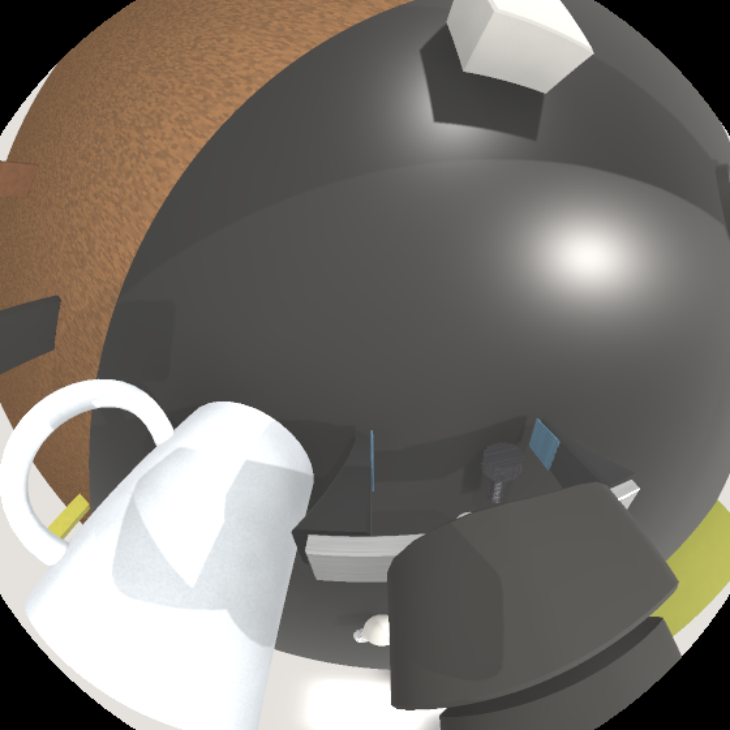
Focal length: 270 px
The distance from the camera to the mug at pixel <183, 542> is 4.4cm.
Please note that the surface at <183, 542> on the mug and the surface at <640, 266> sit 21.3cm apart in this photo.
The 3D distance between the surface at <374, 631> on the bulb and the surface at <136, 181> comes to 141.9cm.
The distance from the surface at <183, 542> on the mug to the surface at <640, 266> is 21.3cm.
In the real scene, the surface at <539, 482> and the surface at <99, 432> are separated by 29.2cm, point to point.
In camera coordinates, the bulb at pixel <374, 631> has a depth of 15.8cm.
